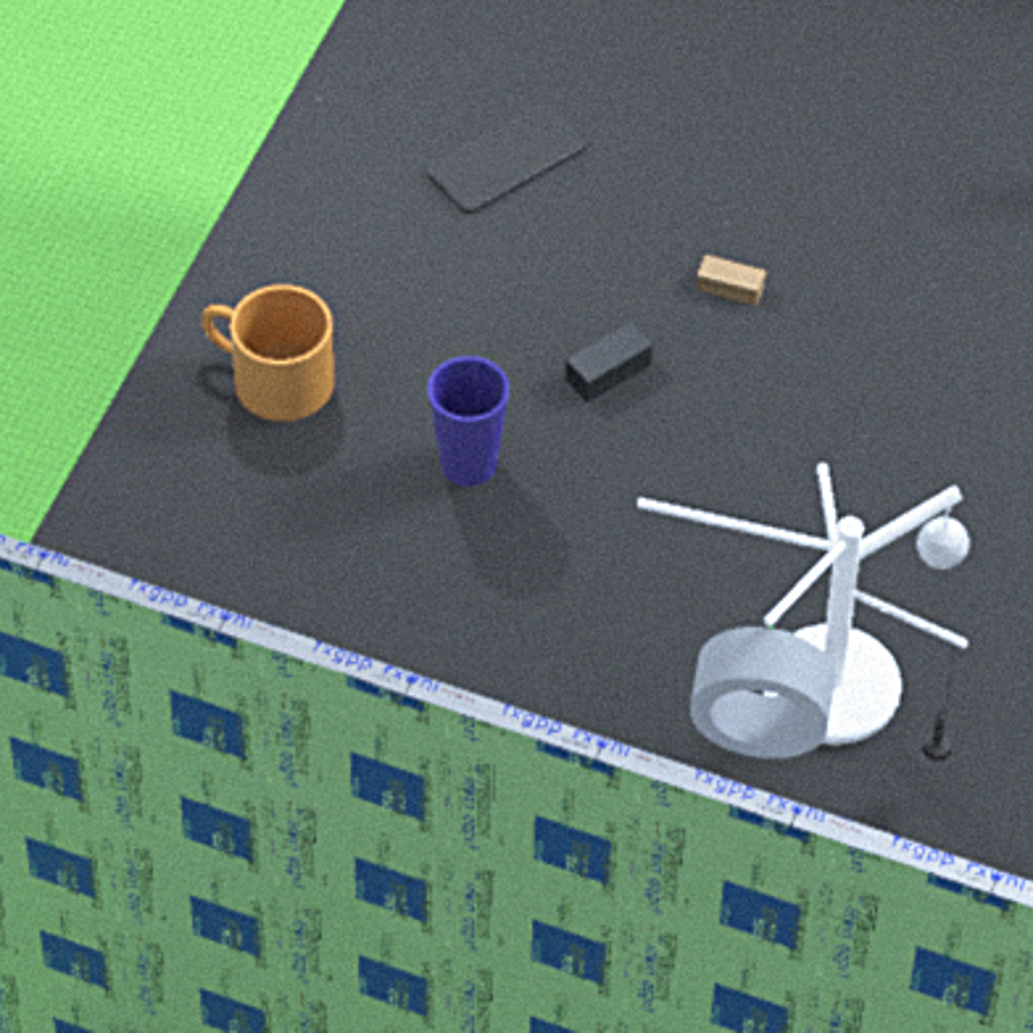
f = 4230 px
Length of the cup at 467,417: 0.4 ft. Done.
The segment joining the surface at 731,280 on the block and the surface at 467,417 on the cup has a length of 1.2 ft.
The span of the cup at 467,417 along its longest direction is 0.4 ft.
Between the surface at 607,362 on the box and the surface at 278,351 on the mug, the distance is 1 ft.
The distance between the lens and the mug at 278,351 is 13.3 ft.
